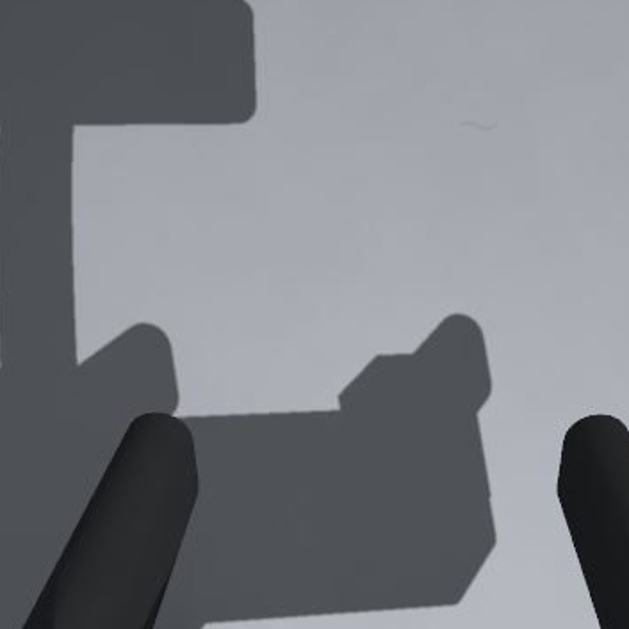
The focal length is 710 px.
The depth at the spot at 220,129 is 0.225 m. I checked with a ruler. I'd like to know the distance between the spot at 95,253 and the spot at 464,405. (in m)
0.12 m

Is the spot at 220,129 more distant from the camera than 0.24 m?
no

